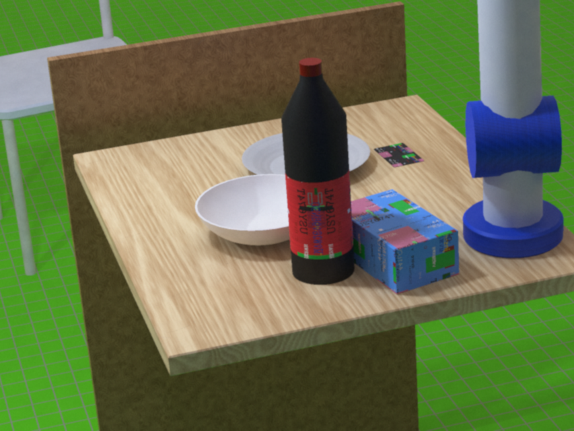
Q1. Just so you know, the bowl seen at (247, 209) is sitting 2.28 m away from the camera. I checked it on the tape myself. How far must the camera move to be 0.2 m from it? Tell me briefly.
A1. That would be 2.08 m.

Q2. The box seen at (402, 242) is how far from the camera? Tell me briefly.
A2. That's 2.02 m.

